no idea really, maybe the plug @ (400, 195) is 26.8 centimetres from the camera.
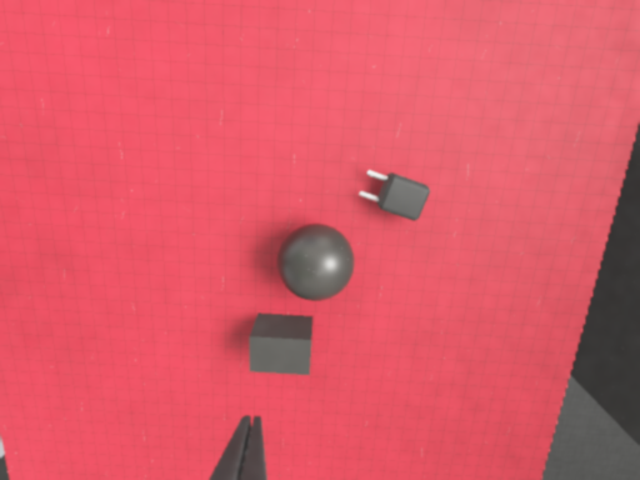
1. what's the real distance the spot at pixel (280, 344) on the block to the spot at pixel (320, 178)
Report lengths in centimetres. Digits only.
15.1
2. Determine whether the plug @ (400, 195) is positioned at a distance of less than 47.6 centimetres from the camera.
Yes
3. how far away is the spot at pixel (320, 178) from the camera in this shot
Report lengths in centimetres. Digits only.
35.3
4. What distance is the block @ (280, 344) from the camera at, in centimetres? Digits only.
34.9
